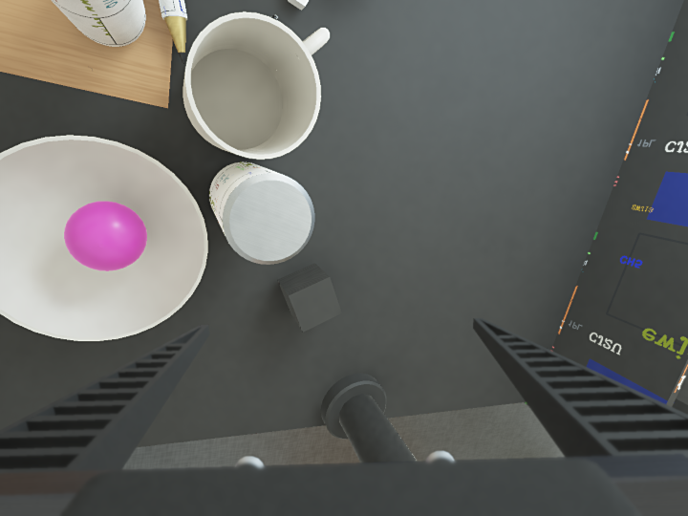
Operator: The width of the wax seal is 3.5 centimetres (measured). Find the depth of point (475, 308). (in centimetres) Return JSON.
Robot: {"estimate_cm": 54.4}
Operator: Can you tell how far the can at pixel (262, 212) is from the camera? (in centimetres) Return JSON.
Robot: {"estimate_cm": 25.3}
